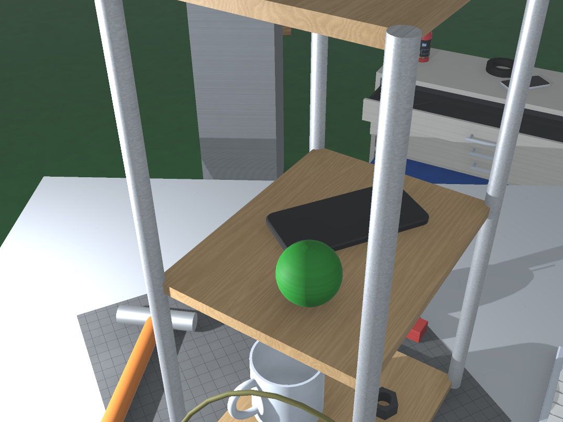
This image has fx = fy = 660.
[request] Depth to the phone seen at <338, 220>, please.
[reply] Close to 0.65 m.
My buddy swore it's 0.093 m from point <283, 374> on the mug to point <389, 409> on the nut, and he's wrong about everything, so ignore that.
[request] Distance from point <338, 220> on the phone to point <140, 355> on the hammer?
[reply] Roughly 0.372 m.
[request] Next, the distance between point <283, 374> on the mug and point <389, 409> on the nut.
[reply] It comes to 0.142 m.
